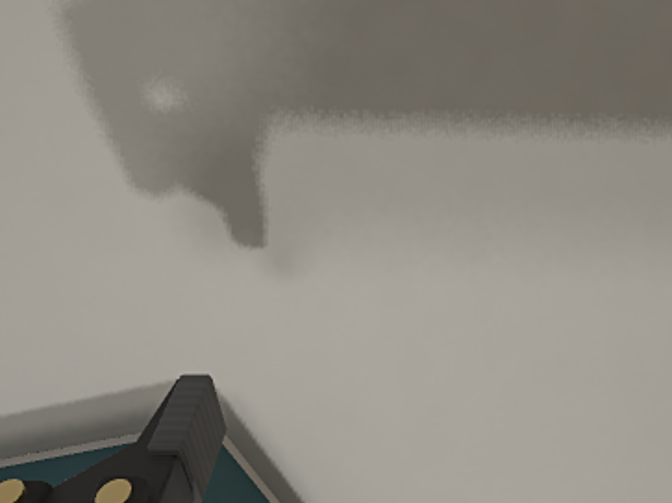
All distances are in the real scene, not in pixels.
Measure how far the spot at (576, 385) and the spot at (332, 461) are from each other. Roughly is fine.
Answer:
7 centimeters
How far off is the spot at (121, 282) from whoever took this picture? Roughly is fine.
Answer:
14 centimeters
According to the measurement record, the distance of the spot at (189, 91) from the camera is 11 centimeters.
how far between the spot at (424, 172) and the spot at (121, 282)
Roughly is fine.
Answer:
7 centimeters
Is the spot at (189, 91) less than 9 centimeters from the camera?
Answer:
nope
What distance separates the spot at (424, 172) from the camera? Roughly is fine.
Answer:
11 centimeters
